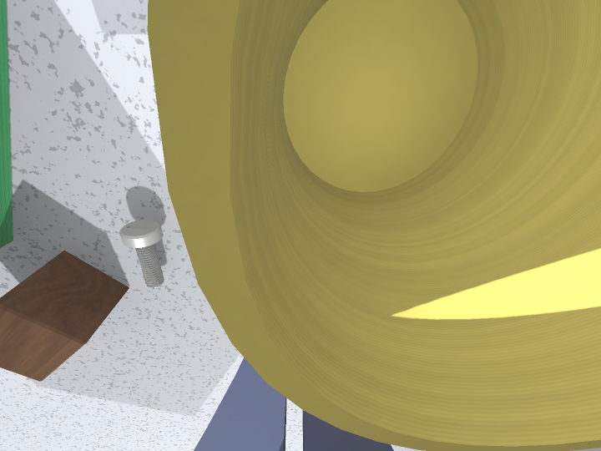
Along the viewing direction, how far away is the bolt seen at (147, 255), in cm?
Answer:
10.7
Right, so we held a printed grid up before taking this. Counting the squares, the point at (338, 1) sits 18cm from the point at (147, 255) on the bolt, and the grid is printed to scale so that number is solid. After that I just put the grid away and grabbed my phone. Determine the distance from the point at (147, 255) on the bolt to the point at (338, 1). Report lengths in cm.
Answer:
18
